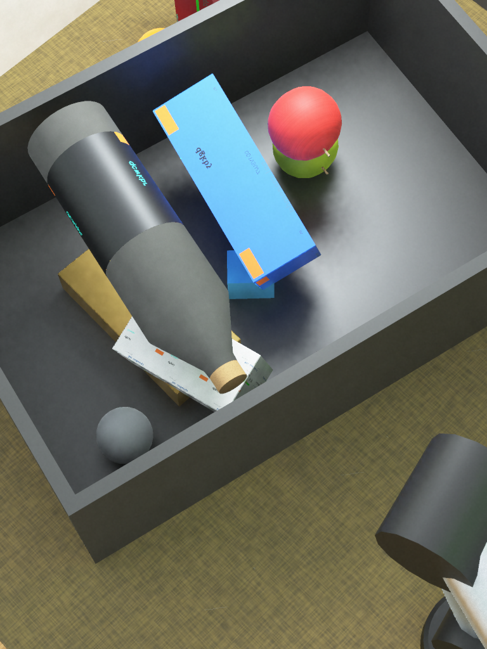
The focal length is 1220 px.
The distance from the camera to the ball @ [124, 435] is 119 cm.
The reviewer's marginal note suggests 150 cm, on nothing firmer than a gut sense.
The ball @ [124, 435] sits 119 cm from the camera.
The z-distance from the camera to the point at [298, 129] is 124 cm.
